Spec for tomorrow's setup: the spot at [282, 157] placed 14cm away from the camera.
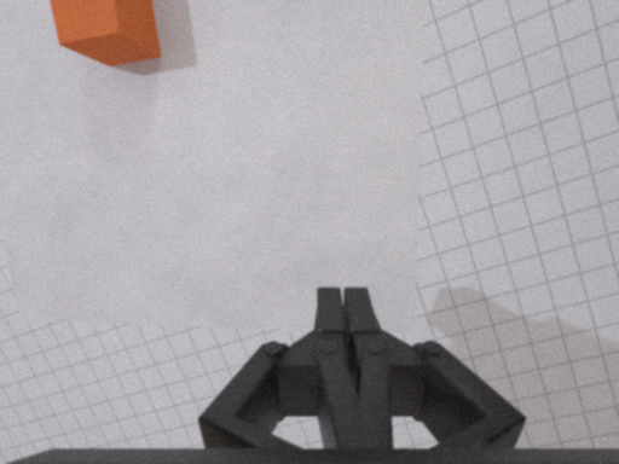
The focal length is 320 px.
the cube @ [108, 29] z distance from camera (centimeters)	15.1
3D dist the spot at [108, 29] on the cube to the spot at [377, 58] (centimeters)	13.1
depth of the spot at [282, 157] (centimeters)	18.3
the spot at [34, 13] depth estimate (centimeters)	18.9
